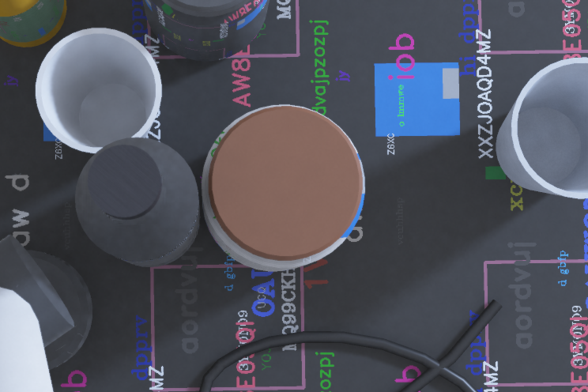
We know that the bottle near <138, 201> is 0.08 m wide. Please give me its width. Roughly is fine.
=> 0.08 m
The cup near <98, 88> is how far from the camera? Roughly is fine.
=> about 1.01 m
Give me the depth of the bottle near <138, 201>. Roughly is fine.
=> about 0.7 m
